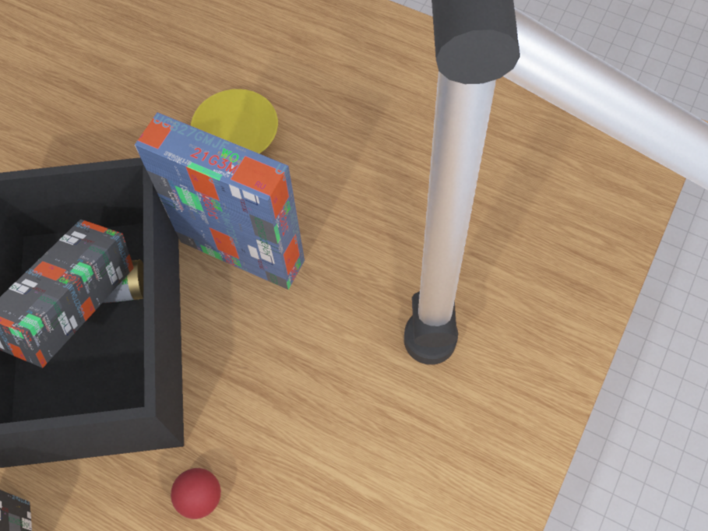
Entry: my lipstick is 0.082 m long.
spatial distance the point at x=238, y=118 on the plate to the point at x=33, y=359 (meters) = 0.538
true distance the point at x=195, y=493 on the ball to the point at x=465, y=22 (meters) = 0.741
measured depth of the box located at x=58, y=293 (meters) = 1.072
